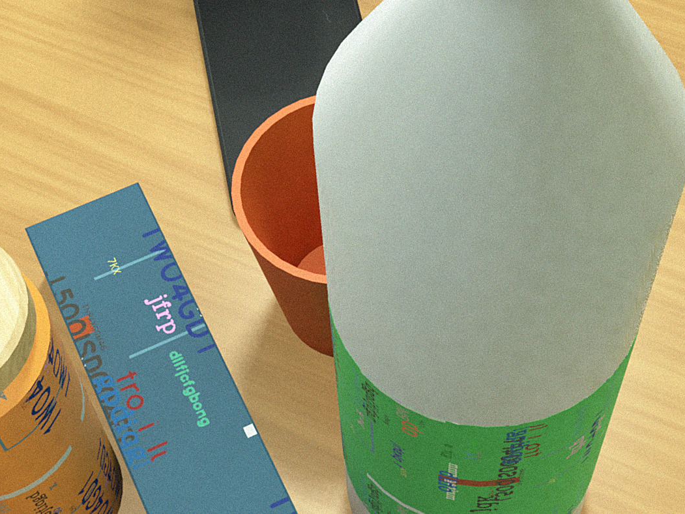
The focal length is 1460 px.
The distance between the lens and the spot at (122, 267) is 54.5 centimetres.
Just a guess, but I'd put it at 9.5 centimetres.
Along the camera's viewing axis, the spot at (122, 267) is 54.5 centimetres out.
